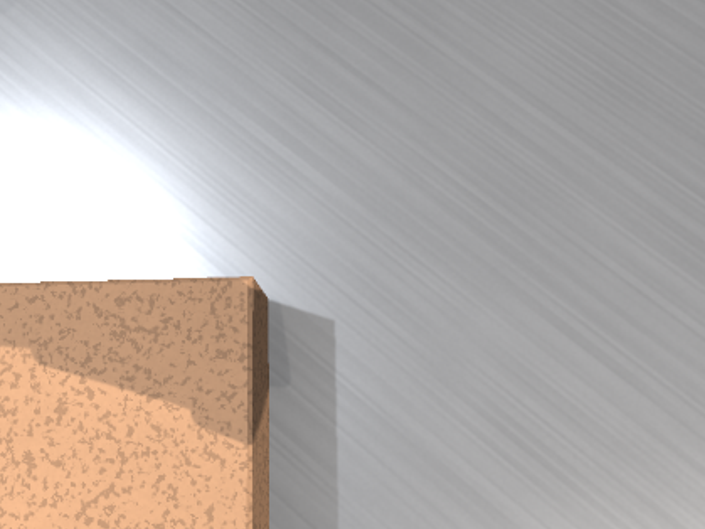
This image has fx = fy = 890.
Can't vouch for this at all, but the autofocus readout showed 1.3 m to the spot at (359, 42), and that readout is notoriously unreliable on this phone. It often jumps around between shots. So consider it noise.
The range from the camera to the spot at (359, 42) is 0.176 m.
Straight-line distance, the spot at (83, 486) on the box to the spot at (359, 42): 0.097 m.
